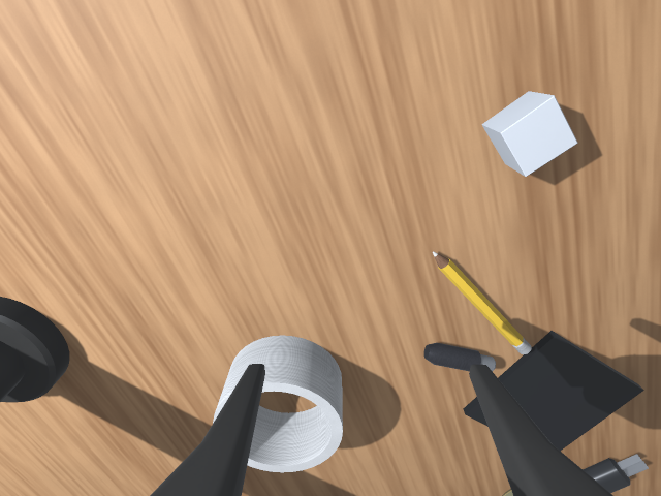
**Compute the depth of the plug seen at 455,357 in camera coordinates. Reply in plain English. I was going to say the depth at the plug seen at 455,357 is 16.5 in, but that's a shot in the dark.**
11.2 in, roughly.

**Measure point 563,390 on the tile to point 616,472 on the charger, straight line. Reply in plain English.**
I'd say 4.3 in.

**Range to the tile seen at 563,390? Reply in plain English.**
It's 12.1 in away.

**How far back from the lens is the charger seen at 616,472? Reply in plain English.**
Roughly 13.3 in.

